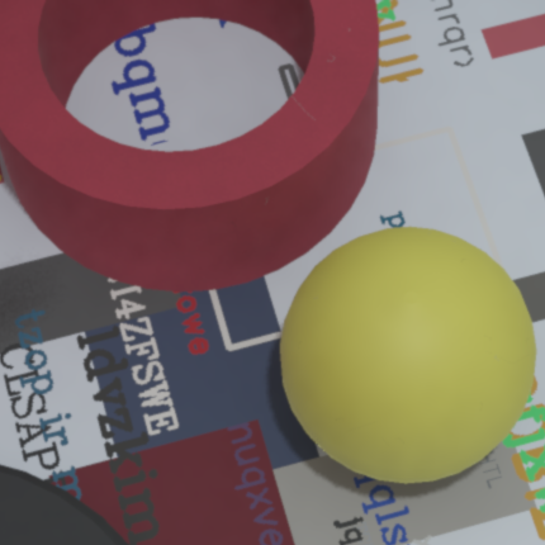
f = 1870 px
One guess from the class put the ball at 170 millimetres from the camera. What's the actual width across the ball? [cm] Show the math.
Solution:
Distance ≈ 47.4 cm
Endpoints: (280, 354), (535, 354)
Apparent size = 535 − 280 = 255 px
True size = distance × apparent size ÷ focal length = 47.4 × 255 ÷ 1870 = 6.5 cm
